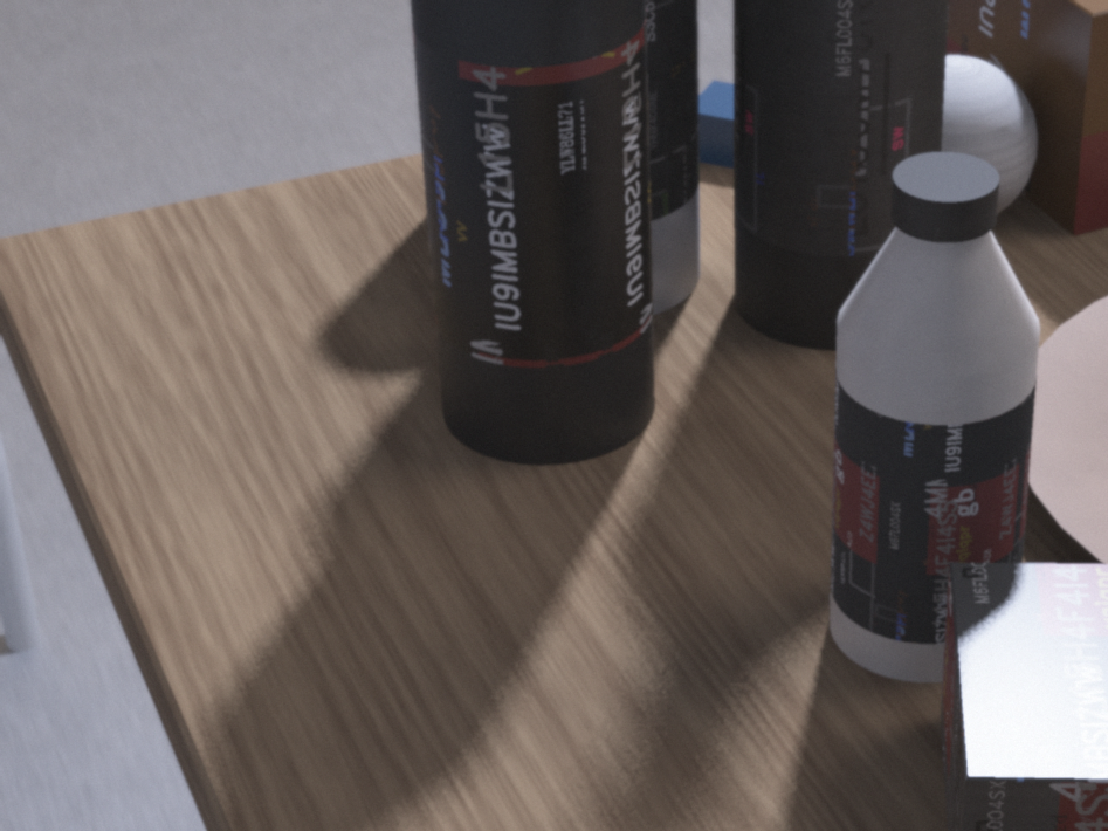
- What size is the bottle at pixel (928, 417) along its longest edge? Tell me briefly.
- Along its longest axis, the bottle at pixel (928, 417) measures 165 mm.
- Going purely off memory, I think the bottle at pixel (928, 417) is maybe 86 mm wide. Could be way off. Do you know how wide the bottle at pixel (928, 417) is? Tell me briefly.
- In reality, the bottle at pixel (928, 417) is 58 mm wide.
